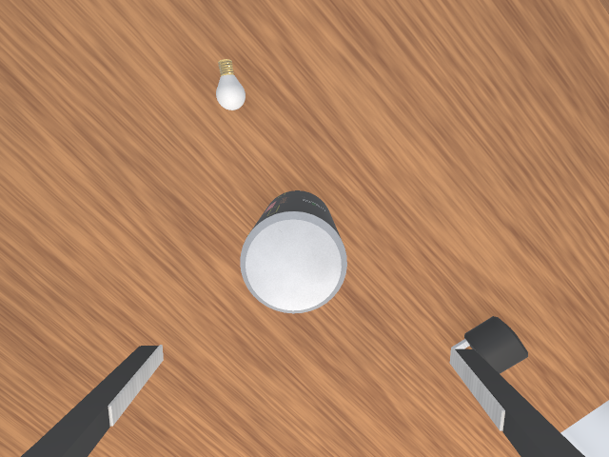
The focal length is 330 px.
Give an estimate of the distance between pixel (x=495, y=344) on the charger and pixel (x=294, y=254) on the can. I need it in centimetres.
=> 23.3
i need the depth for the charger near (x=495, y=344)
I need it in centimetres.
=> 30.8
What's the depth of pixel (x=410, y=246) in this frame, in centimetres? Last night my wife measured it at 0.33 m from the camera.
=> 33
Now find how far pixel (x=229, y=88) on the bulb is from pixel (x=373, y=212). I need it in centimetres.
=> 17.1
